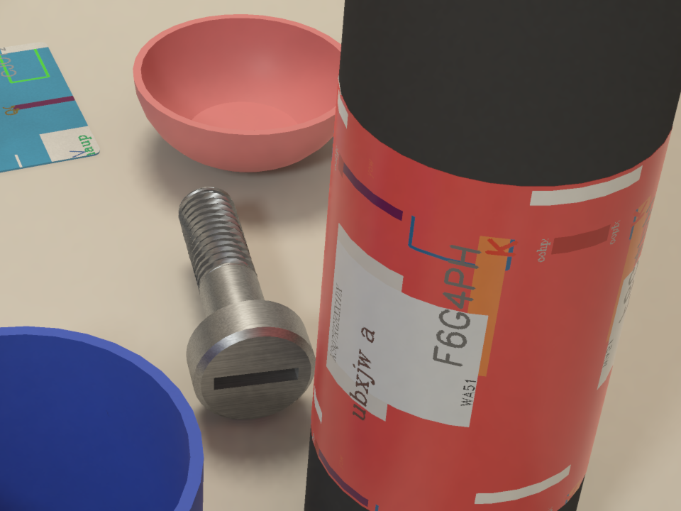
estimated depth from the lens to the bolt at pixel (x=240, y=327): 43.9cm.
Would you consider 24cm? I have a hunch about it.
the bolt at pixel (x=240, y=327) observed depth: 43.9cm.
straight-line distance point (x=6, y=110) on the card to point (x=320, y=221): 13.8cm.
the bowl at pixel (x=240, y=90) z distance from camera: 59.6cm.
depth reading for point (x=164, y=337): 48.9cm.
